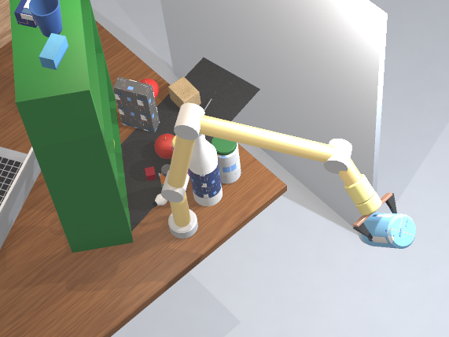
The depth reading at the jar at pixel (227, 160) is 2.9 m.
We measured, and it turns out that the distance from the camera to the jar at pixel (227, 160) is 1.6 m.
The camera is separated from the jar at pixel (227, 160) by 1.6 m.
